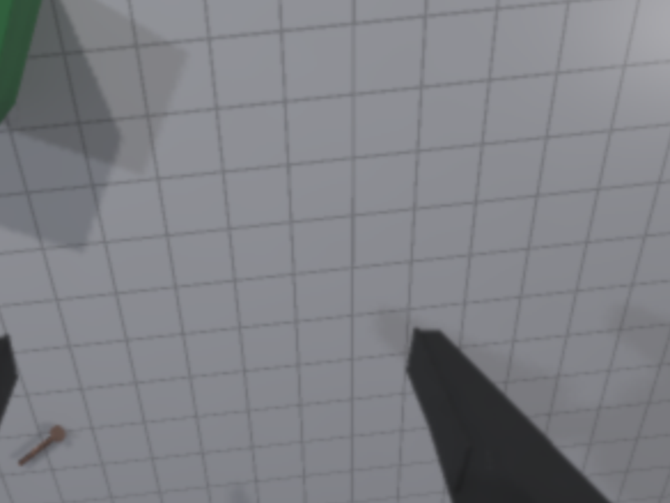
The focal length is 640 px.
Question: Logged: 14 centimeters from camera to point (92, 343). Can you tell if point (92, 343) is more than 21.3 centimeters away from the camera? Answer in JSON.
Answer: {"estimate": false}

